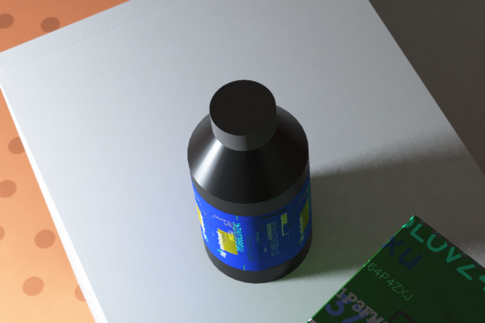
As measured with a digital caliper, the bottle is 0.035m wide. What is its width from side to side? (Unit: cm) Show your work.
Physical span = 3.5 cm (given)
There's nothing to calculate: the width is 3.5 cm.
